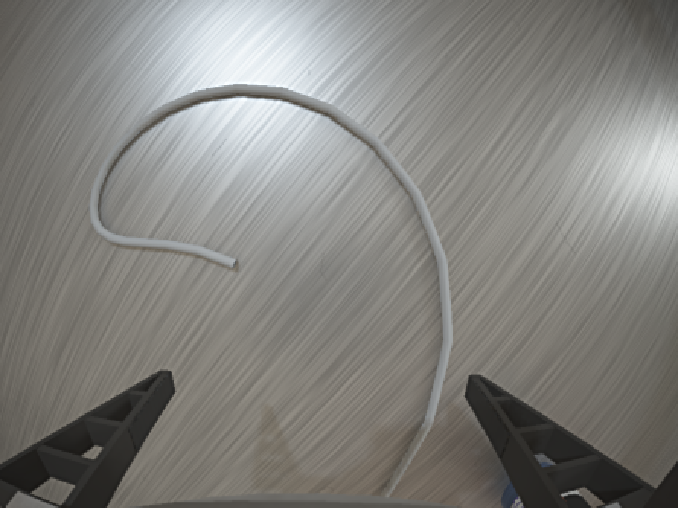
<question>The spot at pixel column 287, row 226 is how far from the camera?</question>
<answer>17.4cm</answer>
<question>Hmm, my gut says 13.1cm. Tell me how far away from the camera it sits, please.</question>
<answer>17.4cm</answer>
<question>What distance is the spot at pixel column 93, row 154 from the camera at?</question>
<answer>16.9cm</answer>
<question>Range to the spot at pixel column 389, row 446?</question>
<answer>18.1cm</answer>
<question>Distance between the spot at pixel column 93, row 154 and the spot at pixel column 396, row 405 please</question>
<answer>23.1cm</answer>
